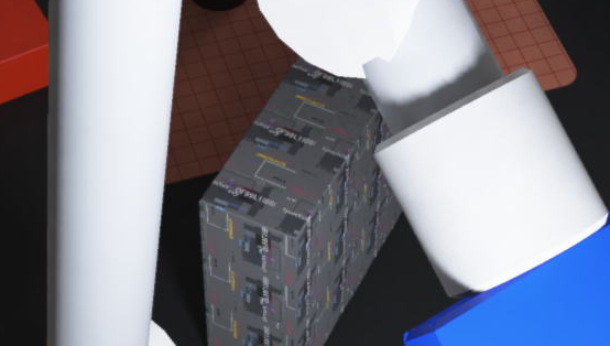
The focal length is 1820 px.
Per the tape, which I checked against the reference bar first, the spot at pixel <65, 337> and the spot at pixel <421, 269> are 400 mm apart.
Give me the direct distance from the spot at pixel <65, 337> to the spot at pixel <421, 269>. 400 mm
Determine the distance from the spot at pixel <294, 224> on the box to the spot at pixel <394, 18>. roughly 361 mm
